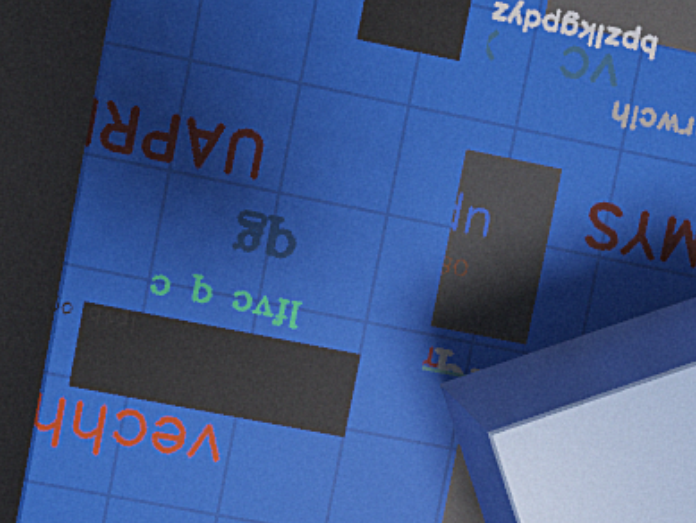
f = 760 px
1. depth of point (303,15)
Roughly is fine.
10 in
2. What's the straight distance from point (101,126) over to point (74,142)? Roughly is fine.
33 in
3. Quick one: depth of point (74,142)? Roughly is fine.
40 in
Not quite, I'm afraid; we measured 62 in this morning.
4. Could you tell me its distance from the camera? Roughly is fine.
62 in
